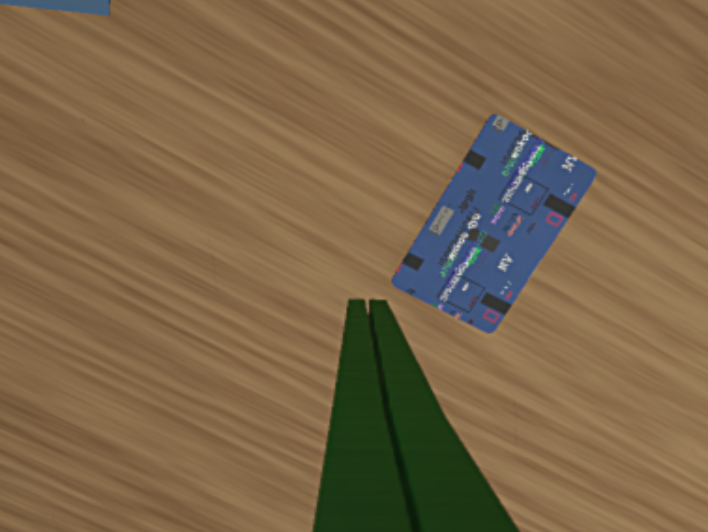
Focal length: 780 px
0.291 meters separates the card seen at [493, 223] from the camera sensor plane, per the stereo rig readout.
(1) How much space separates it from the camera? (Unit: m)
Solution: Relative to the camera, the card seen at [493, 223] sits at a depth of 0.291 meters.
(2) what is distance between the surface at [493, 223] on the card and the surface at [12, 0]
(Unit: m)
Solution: A straight line from the surface at [493, 223] on the card to the surface at [12, 0] would be 0.183 meters long.
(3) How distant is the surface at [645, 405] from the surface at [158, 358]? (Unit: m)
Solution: A straight line from the surface at [158, 358] to the surface at [645, 405] would be 0.195 meters long.
